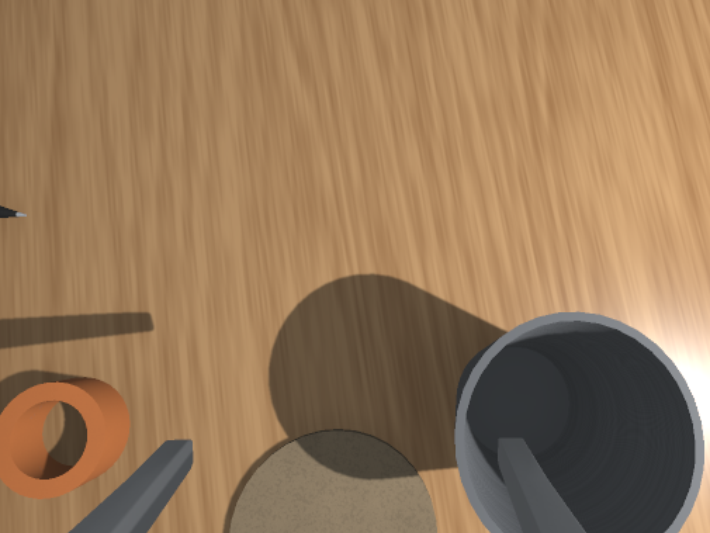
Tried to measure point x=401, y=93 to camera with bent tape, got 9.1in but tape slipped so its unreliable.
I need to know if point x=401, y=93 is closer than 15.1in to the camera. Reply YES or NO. YES
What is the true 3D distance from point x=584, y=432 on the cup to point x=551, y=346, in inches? about 1.6in
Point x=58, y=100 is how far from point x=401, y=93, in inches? about 7in
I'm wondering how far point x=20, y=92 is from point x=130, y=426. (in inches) about 7.1in
